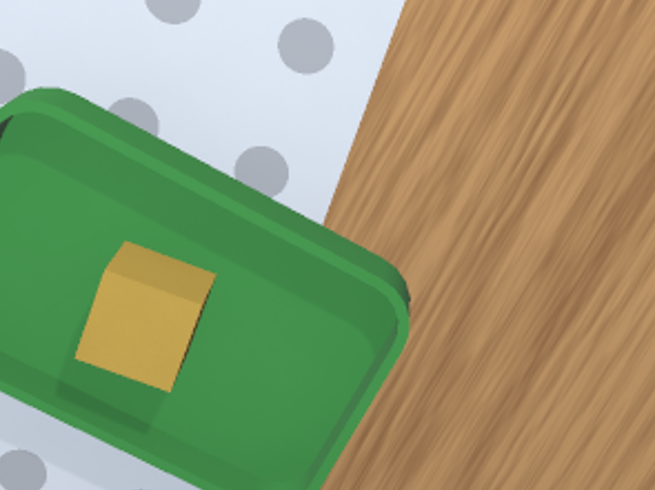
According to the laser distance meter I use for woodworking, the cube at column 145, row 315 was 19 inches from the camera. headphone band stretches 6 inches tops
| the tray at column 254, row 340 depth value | 20 inches |
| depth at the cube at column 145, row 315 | 19 inches |
